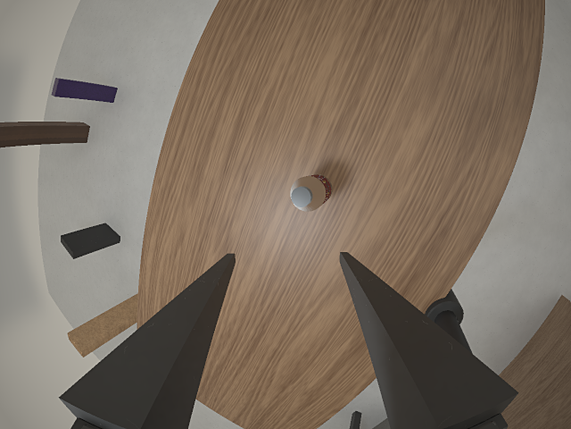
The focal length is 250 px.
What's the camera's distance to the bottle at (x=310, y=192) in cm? 36.8
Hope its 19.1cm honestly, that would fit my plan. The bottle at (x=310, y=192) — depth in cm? 36.8
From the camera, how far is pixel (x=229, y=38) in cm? 47.8
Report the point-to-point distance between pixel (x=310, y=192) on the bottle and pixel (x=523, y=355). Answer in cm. 207
